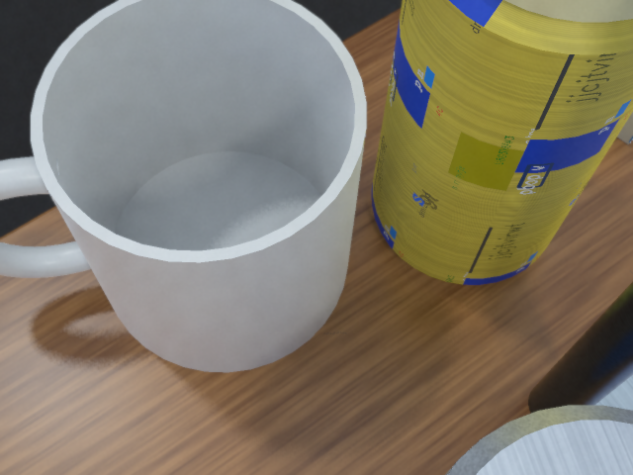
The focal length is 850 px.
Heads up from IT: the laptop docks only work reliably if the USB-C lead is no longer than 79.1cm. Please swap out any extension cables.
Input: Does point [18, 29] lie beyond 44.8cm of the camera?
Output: yep
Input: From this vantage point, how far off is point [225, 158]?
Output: about 31cm
